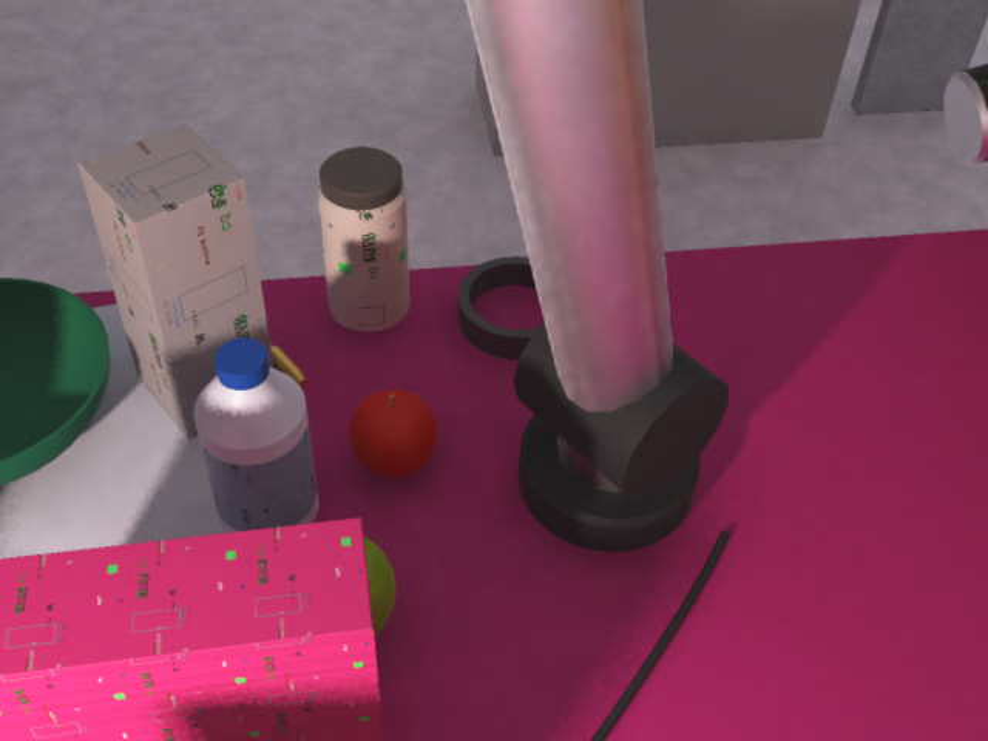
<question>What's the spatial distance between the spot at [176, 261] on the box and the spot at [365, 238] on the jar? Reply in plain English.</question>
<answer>They're about 6 inches apart.</answer>
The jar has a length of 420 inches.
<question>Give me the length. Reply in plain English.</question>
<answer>420 inches can't be right. It looks like about 6 inches.</answer>
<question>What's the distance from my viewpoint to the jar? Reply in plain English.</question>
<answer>Maybe 32 inches.</answer>
